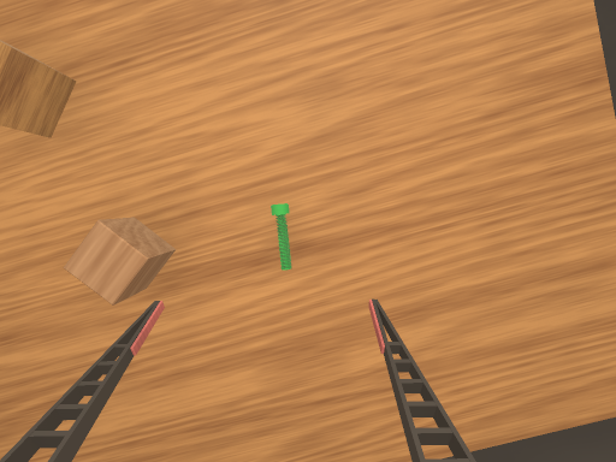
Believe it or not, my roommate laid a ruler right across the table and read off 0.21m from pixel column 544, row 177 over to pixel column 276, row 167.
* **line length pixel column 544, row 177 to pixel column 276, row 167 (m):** 0.21
